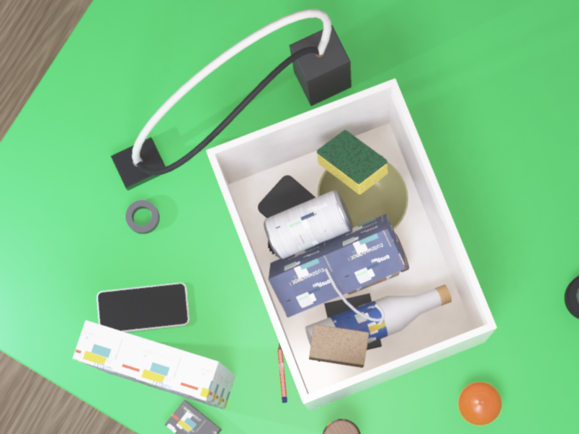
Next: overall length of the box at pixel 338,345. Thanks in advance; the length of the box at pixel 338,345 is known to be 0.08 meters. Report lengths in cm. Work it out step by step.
True size = 8.0 cm (your figure)
No estimate is needed, so the answer is 8.0 cm.
